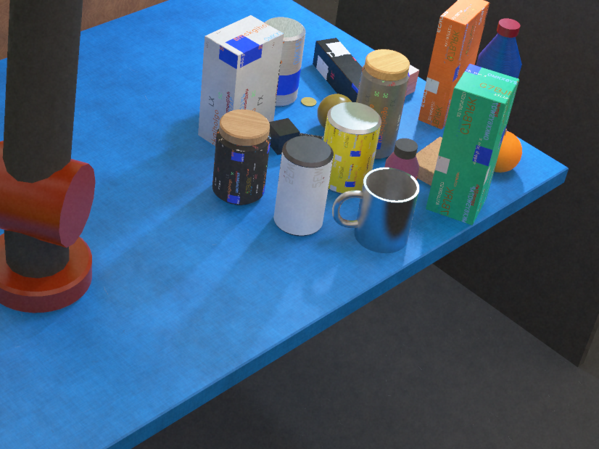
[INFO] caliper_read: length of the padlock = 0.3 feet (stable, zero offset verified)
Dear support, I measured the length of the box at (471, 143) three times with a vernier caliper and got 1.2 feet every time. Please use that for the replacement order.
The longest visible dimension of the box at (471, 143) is 1.2 feet.
